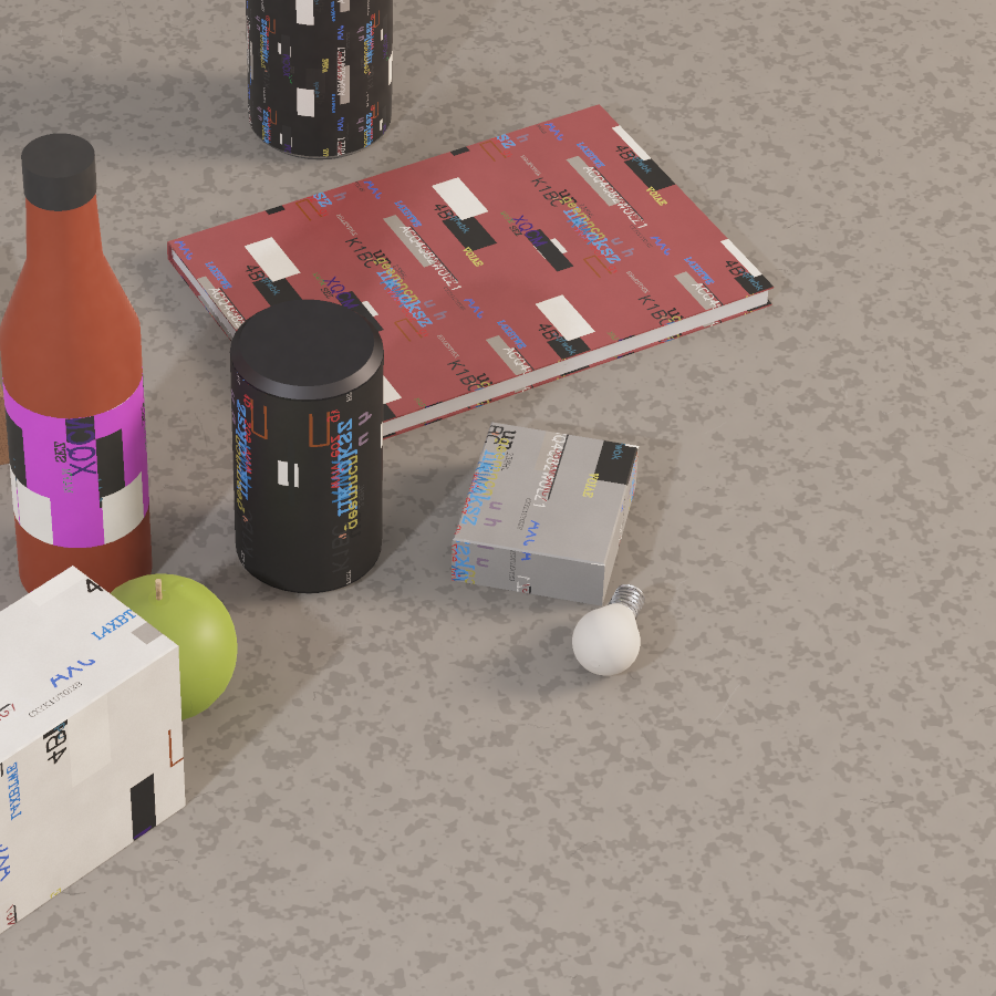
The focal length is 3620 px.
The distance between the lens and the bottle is 1.51 metres.
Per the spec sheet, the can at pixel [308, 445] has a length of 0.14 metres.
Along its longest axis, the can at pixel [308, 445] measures 0.14 metres.
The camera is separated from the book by 1.87 metres.
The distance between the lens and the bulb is 1.64 metres.
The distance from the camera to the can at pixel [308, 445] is 1.64 metres.
